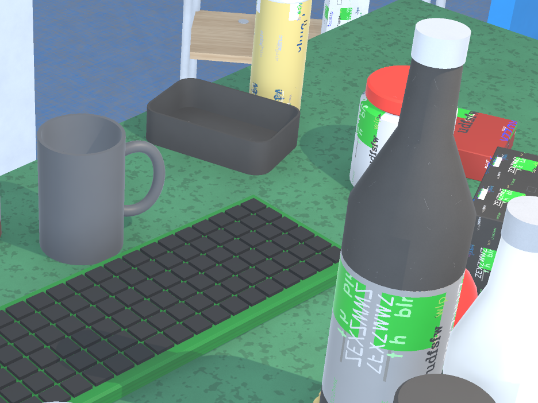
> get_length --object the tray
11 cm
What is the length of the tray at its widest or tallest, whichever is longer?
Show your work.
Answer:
Actual size ≈ 11.0 cm (from the question)
Answer: 11.0 cm
